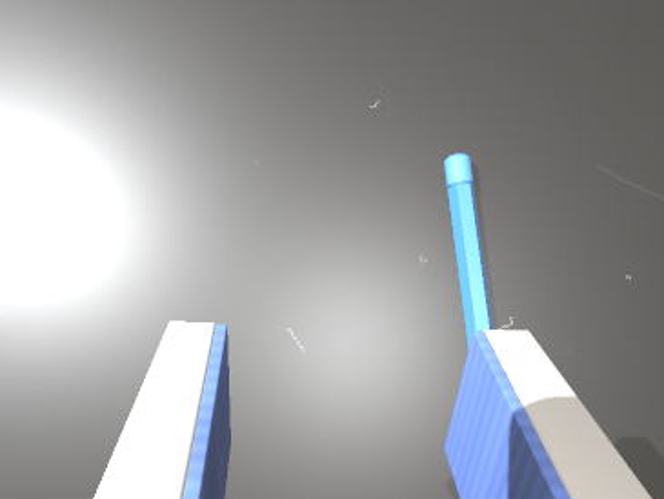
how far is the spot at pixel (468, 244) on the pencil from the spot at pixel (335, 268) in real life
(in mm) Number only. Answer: 41
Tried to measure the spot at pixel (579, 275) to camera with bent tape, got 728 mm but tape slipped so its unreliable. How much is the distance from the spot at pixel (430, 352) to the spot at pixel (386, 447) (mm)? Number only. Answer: 32
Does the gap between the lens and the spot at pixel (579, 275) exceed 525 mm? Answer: no
